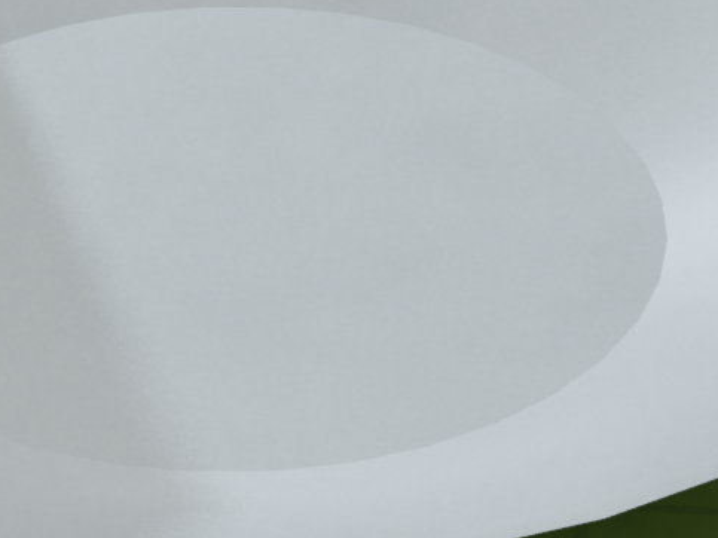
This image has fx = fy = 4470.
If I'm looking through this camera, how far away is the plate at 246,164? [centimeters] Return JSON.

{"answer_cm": 57.1}

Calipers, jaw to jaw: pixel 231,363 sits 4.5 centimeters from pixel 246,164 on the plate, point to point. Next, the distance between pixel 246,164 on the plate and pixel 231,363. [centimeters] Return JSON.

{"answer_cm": 4.5}

